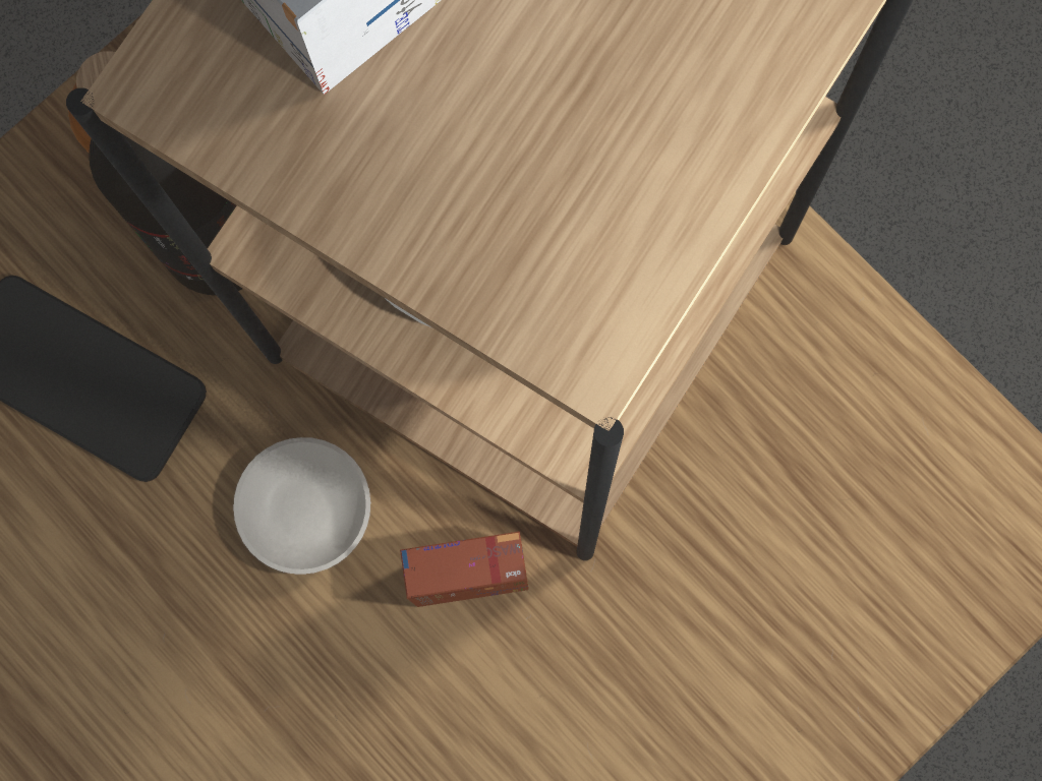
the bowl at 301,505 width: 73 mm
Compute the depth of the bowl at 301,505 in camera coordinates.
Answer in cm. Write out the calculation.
Real size = 7.3 cm (as stated)
Edge pixels: (253, 554), (350, 457)
Size in pixels = sqrt((350 - 253)^2 + (554 - 457)^2) = 137 px
Focal length ≈ 1800 px
Depth = focal length * real size / size in pixels = 1800 * 7.3 / 137 = 95.9 cm
